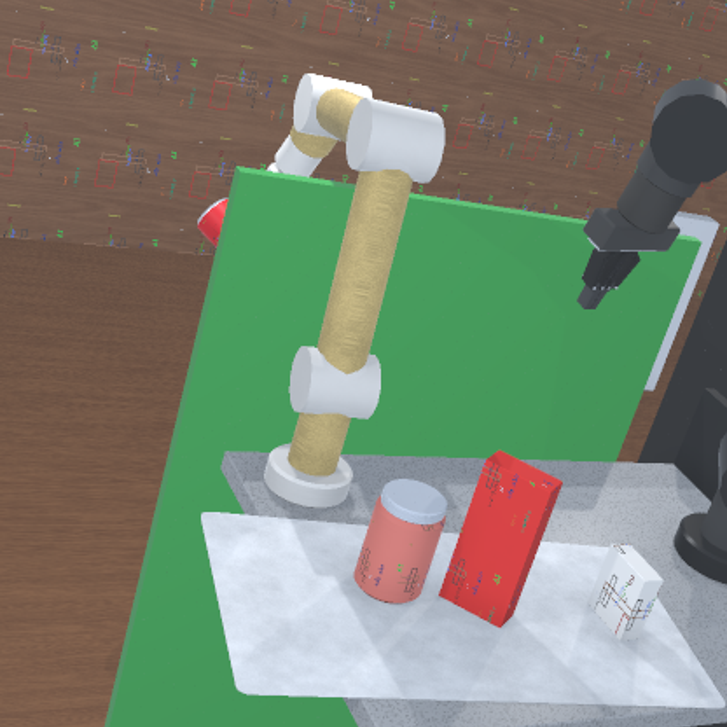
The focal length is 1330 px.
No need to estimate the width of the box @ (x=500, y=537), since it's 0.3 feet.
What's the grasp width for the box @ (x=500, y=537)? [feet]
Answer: 0.3 feet
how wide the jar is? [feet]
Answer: About 0.3 feet
